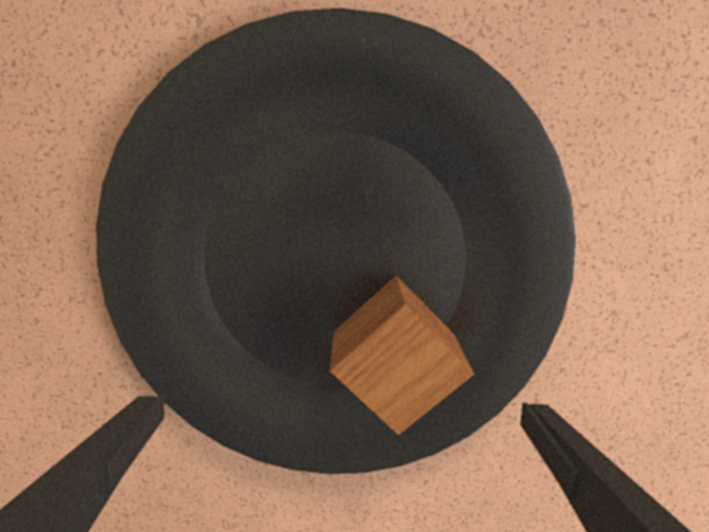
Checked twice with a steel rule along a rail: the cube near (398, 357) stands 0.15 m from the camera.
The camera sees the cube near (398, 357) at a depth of 0.15 m.
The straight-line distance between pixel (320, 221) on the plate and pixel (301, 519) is 0.13 m.
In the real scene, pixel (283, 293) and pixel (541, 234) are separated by 0.09 m, point to point.
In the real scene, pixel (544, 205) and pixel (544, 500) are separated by 0.13 m, point to point.
